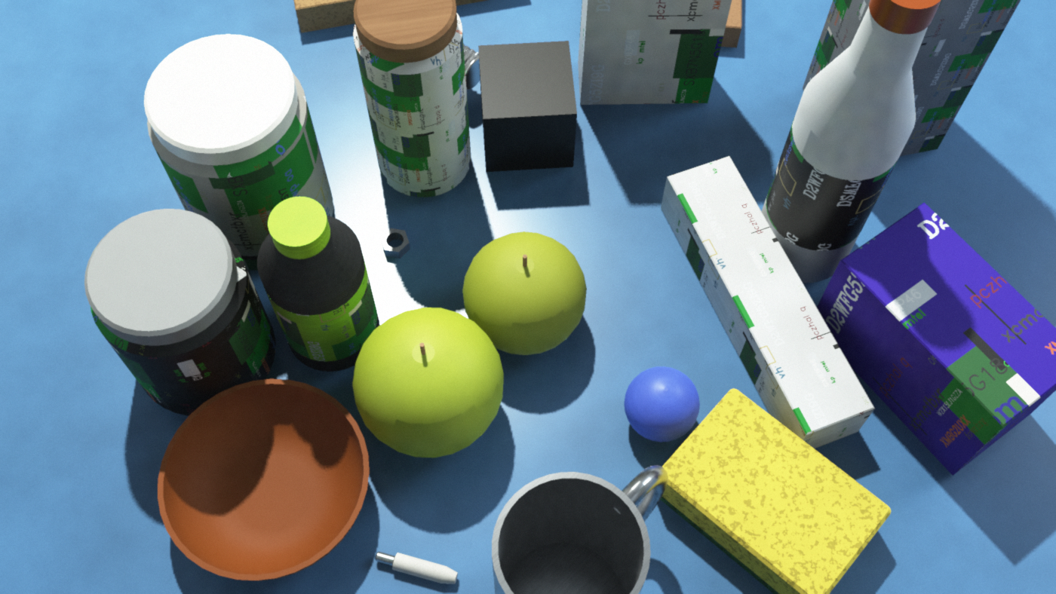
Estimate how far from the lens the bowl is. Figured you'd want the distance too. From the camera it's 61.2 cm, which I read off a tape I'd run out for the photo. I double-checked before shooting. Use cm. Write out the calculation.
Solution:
Distance from the camera ≈ 61.2 cm (from the question)
So the depth is 61.2 cm.
